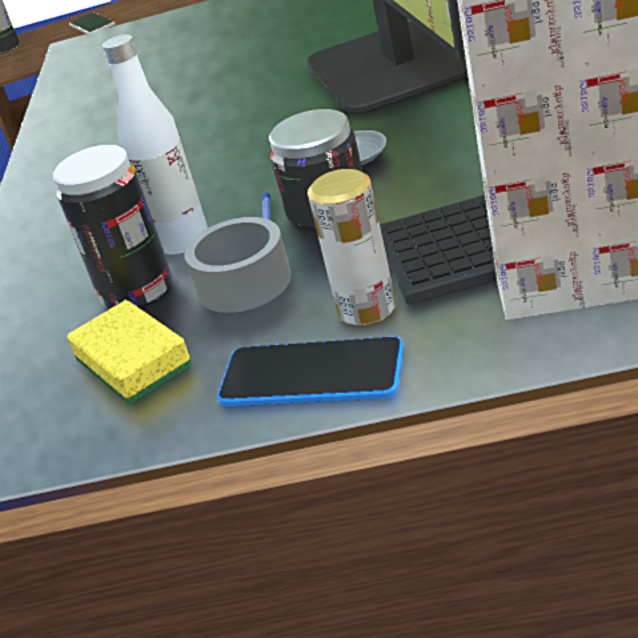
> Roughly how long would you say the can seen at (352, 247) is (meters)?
Around 0.139 meters, longest side.
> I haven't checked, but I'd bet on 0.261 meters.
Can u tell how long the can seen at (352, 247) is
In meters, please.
It's about 0.139 meters long.
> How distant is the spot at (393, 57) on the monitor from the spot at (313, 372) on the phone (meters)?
My estimate is 0.619 meters.
